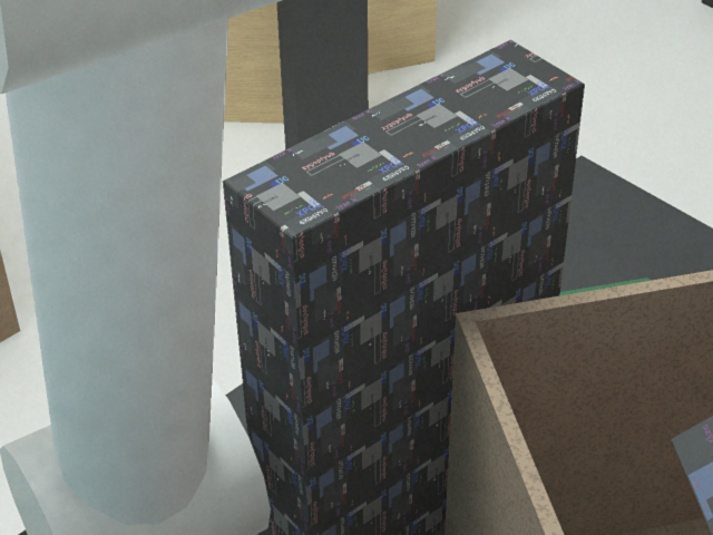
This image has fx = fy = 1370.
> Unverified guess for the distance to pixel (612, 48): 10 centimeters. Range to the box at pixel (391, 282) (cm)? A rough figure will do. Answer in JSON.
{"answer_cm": 71}
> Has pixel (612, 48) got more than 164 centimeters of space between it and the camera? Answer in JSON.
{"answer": true}
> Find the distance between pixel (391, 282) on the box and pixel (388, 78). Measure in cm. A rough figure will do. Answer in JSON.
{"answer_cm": 172}
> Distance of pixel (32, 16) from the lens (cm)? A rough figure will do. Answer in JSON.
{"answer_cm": 39}
